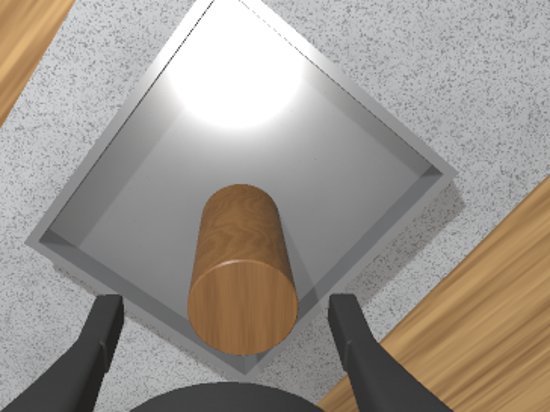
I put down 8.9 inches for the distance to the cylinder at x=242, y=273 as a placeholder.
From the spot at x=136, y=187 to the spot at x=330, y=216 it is 3.8 inches.
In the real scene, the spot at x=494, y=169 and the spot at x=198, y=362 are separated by 7.4 inches, point to point.
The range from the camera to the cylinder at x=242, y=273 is 6.7 inches.
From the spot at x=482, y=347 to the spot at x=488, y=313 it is 0.9 inches.
